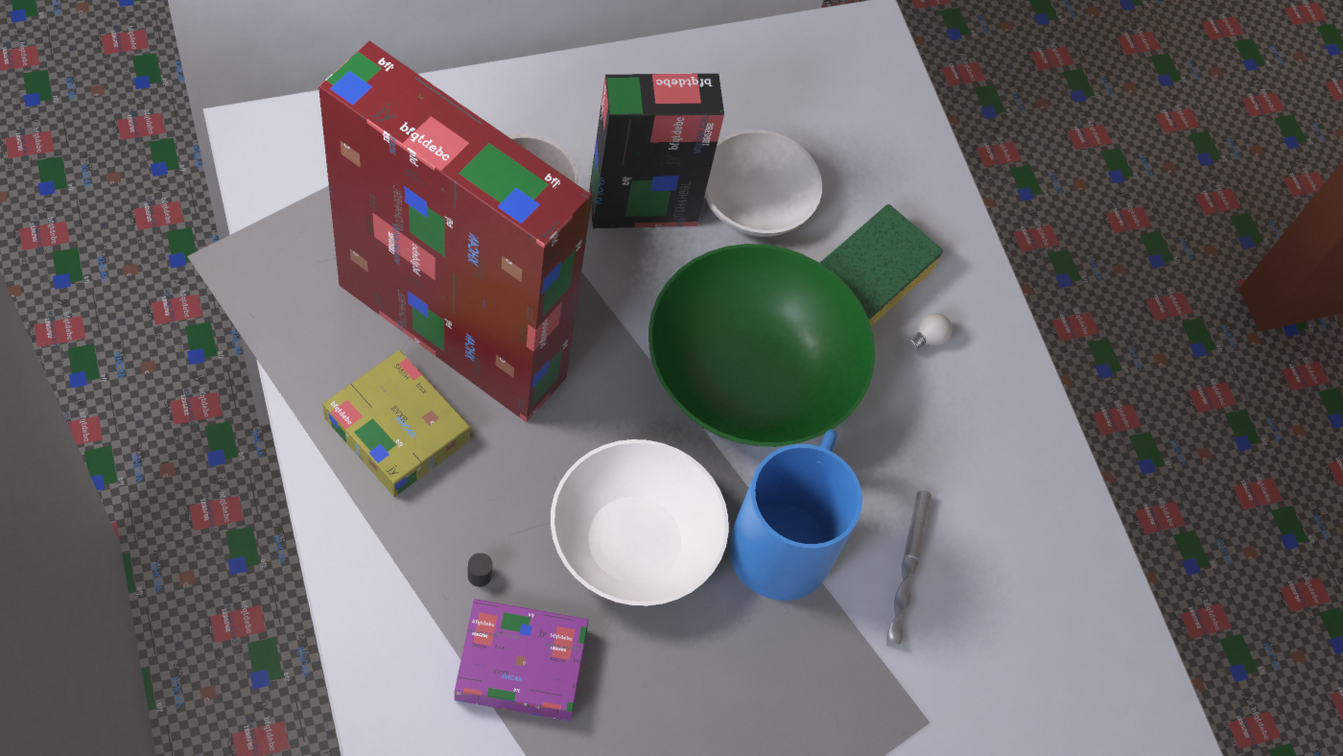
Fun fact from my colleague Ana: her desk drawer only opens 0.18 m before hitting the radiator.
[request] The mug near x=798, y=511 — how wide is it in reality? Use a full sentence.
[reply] The mug near x=798, y=511 has a width of 0.08 m.
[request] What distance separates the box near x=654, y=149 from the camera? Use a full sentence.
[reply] The box near x=654, y=149 is at a depth of 1.34 m.
